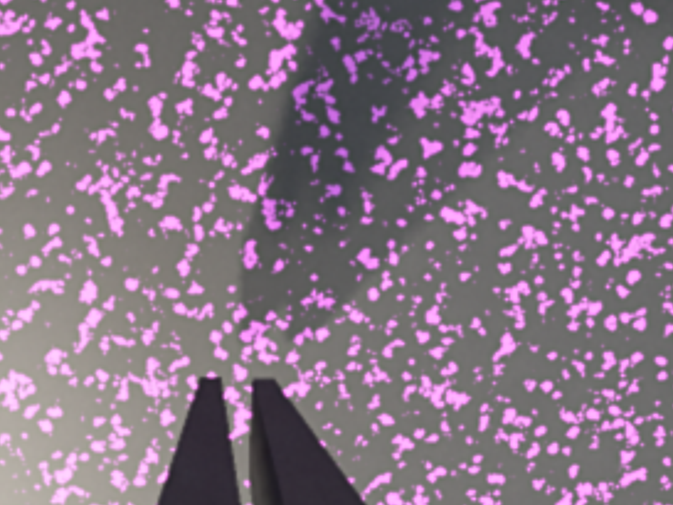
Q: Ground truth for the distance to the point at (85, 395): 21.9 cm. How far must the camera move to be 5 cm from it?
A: 16.9 cm
